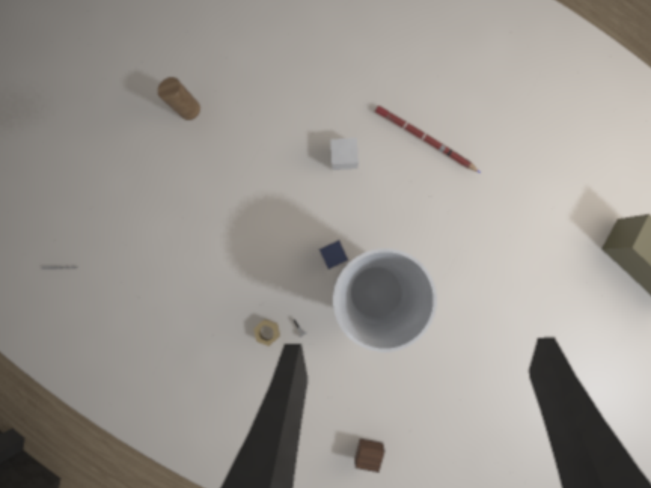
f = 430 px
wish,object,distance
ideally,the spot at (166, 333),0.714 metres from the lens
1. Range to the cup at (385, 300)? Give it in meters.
0.461 metres.
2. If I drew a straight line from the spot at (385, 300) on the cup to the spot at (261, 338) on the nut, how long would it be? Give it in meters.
0.142 metres.
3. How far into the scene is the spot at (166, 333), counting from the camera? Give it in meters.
0.475 metres.
